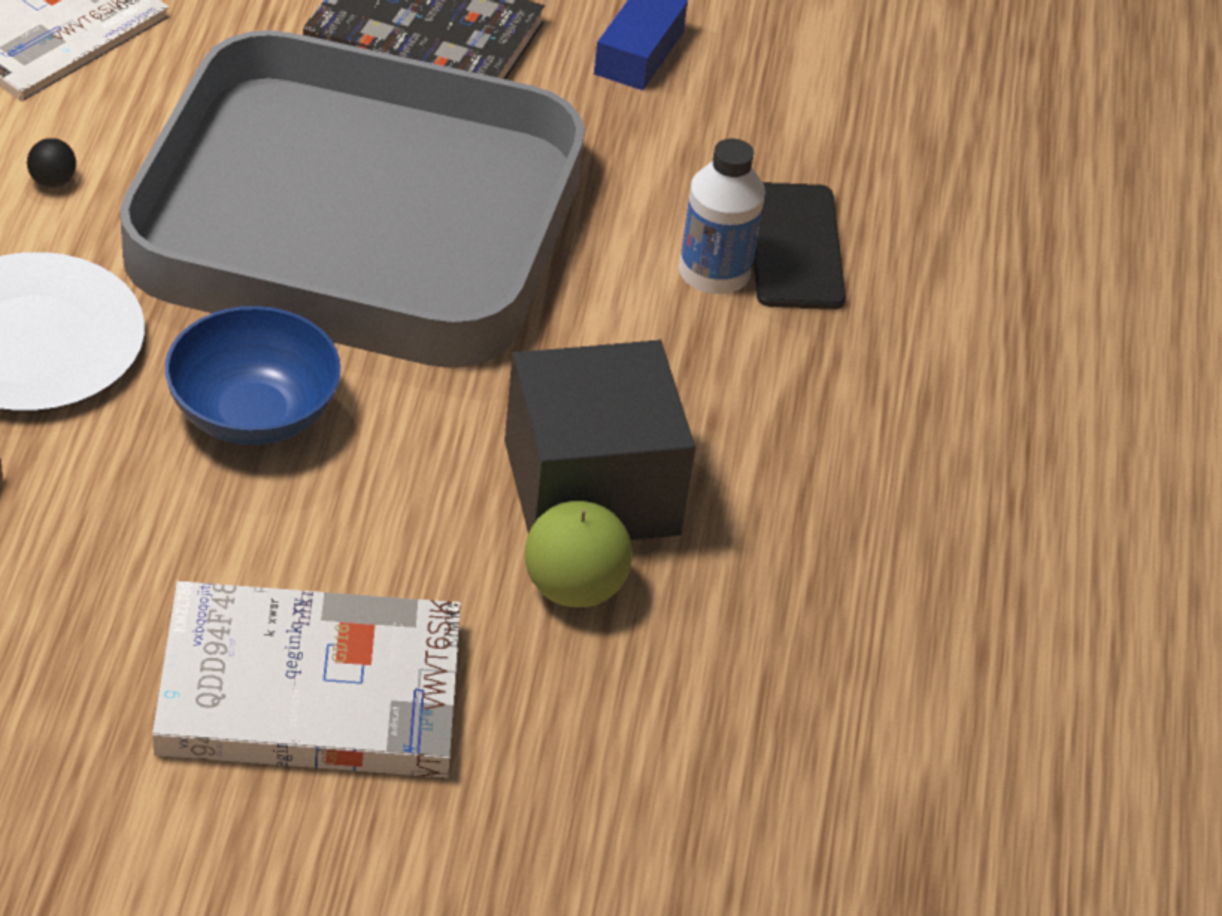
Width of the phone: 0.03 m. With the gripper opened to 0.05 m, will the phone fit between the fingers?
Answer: yes
